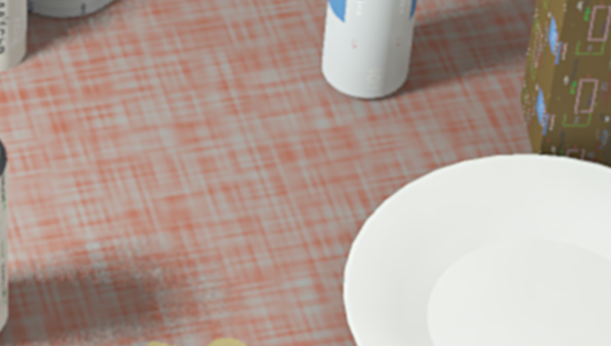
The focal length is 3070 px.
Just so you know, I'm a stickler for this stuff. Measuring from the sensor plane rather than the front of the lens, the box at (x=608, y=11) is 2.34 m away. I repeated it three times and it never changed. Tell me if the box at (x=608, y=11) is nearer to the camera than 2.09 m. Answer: No
